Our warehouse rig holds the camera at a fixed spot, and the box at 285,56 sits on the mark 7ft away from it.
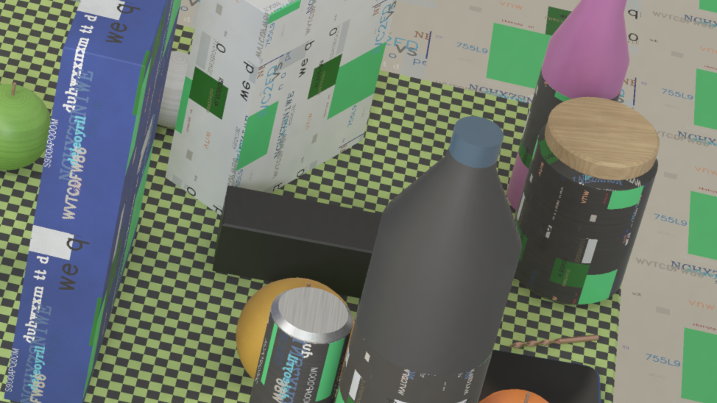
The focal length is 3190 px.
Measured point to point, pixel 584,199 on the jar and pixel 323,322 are 1ft apart.
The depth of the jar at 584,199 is 7ft.
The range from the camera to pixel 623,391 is 10ft.
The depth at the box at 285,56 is 7ft.
